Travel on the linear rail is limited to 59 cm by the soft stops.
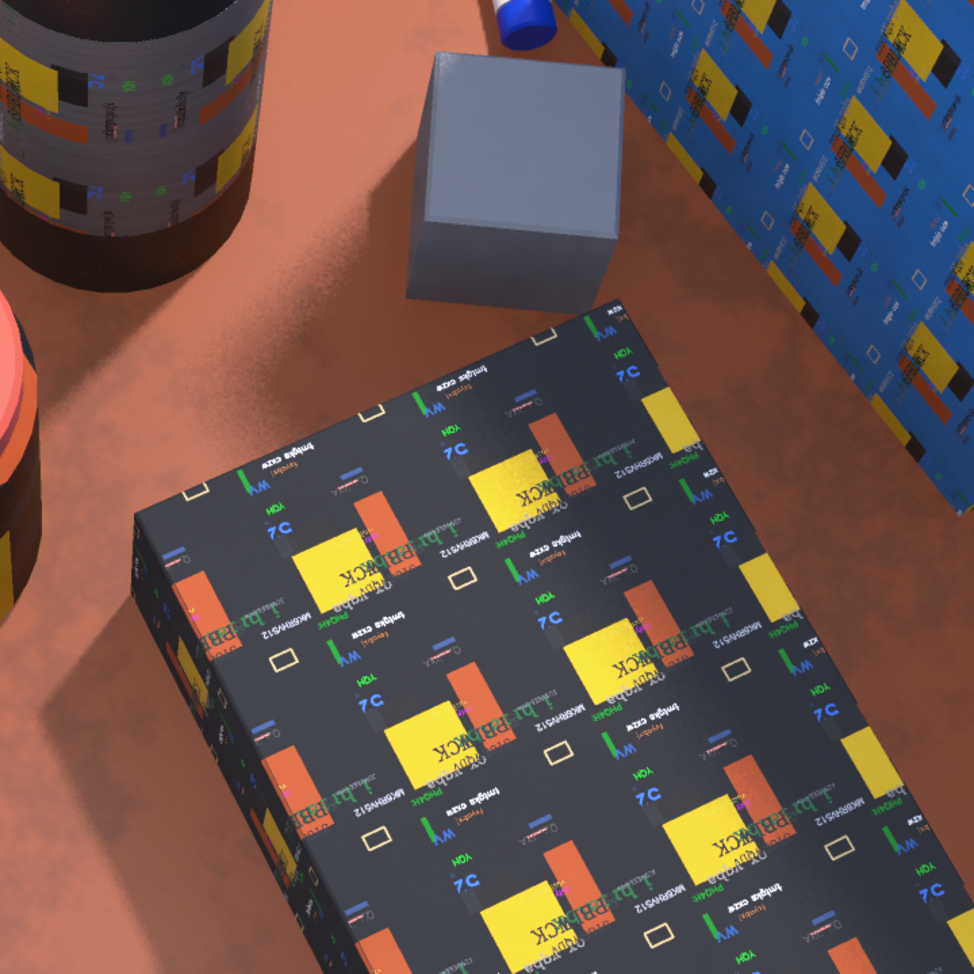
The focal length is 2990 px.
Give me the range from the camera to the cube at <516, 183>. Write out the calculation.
Actual span ≈ 6.0 cm
Edges: (414, 174), (619, 193)
Span in the image = √((619 − 414)² + (193 − 174)²) = 206 px
Distance = focal length × actual span / span in the image = 2990 × 6.0 / 206 = 87.1 cm
